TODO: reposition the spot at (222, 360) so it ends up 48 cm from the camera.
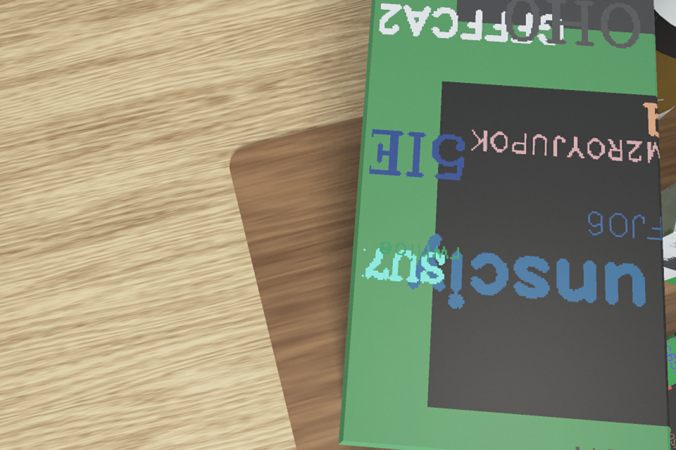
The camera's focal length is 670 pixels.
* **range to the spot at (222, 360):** 35 cm
